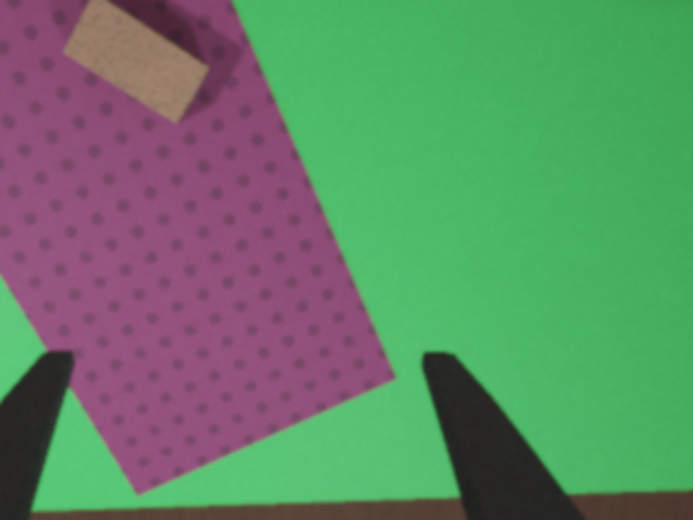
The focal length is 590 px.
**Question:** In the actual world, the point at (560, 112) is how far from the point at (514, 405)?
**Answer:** Estimated: 8.7 inches.

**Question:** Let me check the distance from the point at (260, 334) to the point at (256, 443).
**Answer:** Roughly 3.6 inches in a straight line.

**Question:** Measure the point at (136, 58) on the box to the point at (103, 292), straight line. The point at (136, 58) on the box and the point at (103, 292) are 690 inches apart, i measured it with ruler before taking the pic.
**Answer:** It looks closer to 6.3 inches, so I'd double-check that 690 inches.

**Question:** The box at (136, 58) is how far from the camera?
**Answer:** Close to 13.1 inches.

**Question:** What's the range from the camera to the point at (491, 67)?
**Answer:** Somewhere near 16.6 inches.

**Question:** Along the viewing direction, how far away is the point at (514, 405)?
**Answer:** I'd estimate 19.4 inches.

